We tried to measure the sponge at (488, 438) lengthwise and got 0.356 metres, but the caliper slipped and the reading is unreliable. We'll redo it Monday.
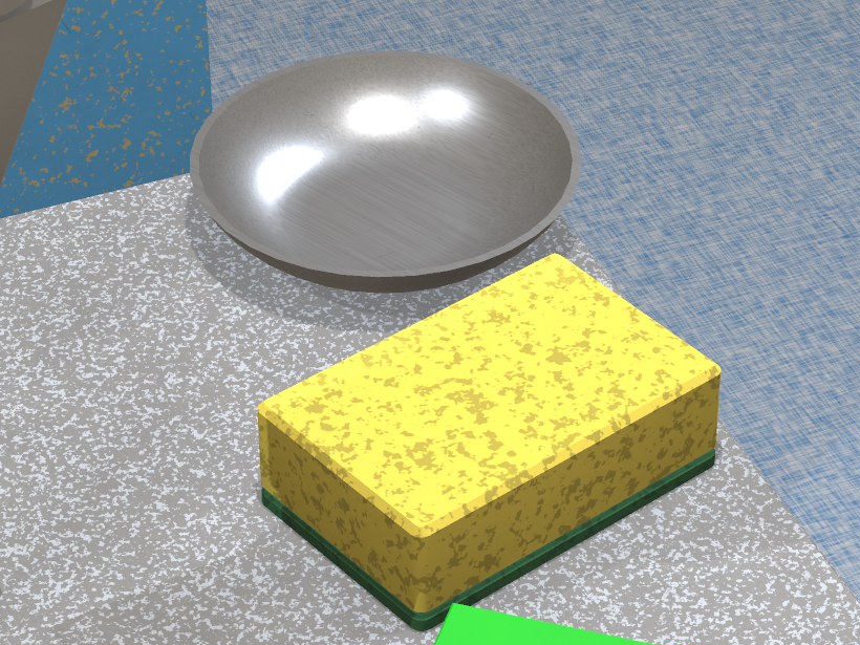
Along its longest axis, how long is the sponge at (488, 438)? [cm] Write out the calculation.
Depth ≈ 93.5 cm
Opposite edges: (305, 538), (668, 330)
Size in the image = √((668 − 305)² + (538 − 330)²) = 418 px
Focal length ≈ 3260 px
Physical size = depth × size in the image ÷ focal length = 93.5 × 418 ÷ 3260 = 12.0 cm
